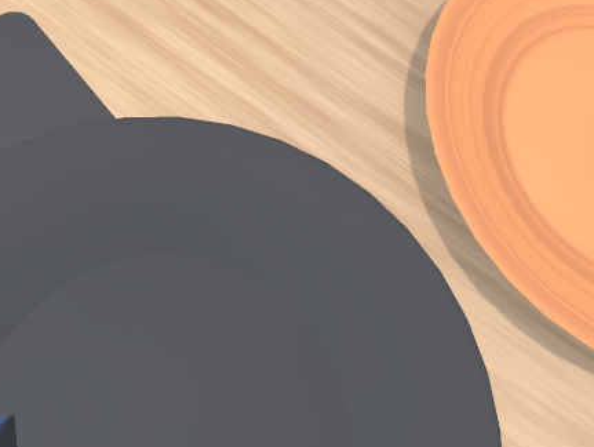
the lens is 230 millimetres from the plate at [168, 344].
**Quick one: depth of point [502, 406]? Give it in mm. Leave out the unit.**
258

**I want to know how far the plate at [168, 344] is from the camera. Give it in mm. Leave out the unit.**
230

